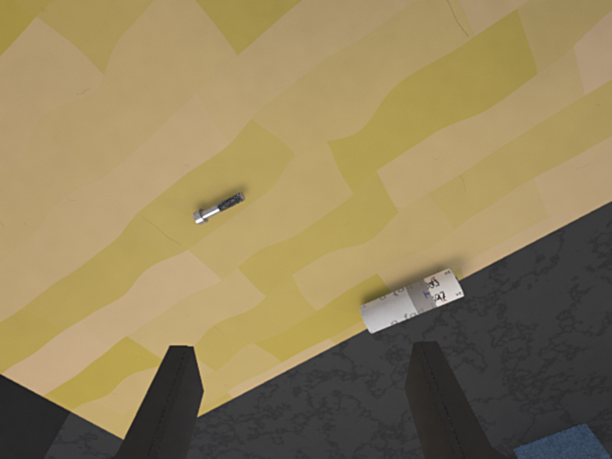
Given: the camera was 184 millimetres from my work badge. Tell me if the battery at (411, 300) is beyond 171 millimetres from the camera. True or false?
true
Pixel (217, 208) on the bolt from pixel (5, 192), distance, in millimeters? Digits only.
128
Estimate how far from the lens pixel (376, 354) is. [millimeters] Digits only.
1401
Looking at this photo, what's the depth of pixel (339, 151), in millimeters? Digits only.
207
